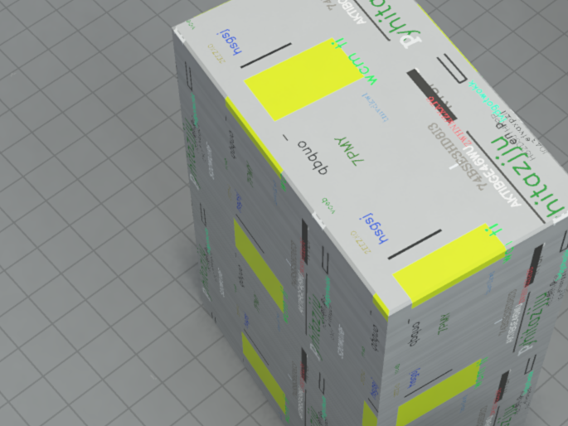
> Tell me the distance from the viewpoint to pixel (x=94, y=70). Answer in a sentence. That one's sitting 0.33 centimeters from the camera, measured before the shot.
0.33 centimeters can't be right. It looks like about 56.5 centimeters.
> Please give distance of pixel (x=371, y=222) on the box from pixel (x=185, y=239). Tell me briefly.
Around 18.4 centimeters.
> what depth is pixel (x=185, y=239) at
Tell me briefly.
Depth: 52.2 centimeters.
